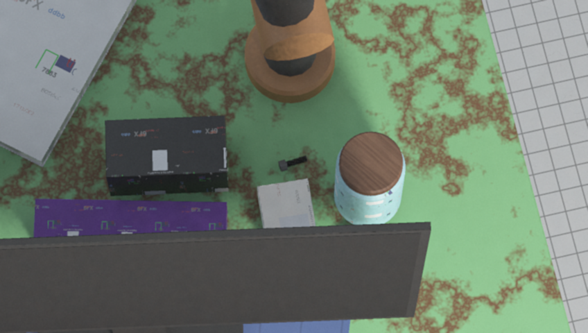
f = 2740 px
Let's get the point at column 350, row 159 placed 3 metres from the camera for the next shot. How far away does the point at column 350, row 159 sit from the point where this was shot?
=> 2.85 metres
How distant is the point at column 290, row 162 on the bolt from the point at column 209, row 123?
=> 0.11 metres
